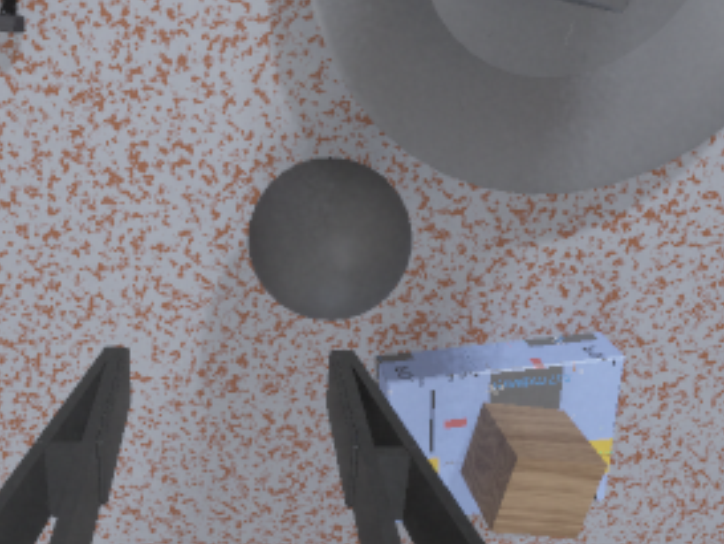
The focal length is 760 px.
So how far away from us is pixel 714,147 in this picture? approx. 12.5 inches
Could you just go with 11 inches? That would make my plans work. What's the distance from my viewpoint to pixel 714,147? approx. 12.5 inches
